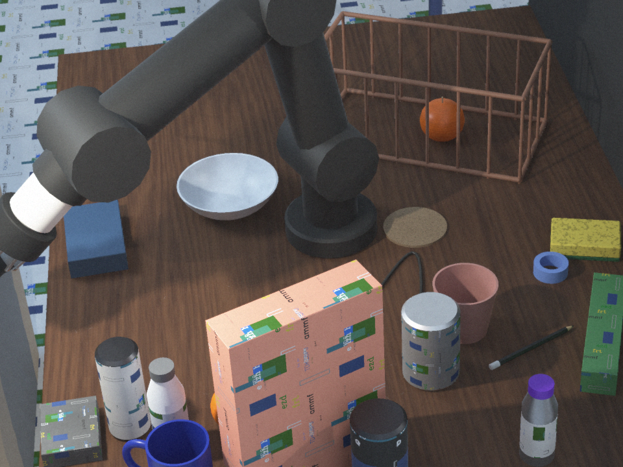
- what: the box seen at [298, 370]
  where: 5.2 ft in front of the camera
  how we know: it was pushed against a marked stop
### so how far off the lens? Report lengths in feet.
5.2

